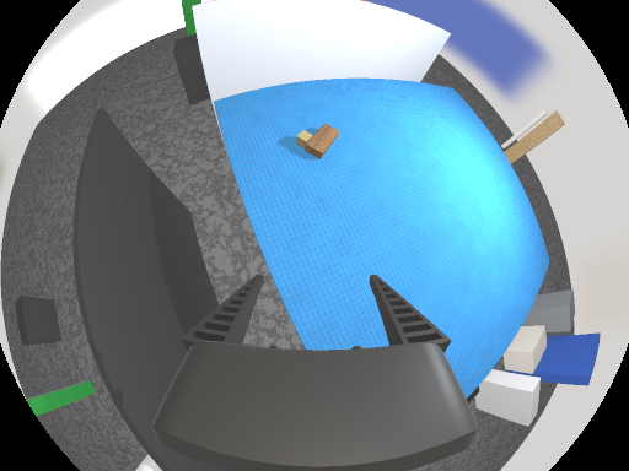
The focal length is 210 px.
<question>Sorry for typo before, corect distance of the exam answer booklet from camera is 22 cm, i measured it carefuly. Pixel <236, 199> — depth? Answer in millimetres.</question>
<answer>1101</answer>
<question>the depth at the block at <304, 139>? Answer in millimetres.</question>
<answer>457</answer>
